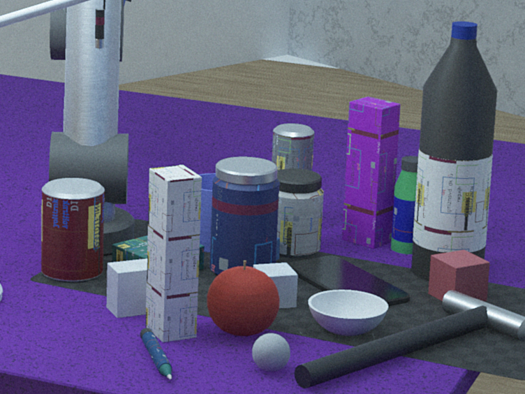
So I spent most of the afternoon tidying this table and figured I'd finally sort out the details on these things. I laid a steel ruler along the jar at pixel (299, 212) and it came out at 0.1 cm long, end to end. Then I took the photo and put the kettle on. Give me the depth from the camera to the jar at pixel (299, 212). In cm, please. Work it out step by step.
0.1 cm can't be right, so I'll go by the picture.
Real size ≈ 11.0 cm
Edges: (300, 169), (300, 257)
Apparent size = 257 - 169 = 88 px
Focal length ≈ 1760 px
Depth = focal length · real size / apparent size = 1760 · 11.0 / 88 = 220.0 cm
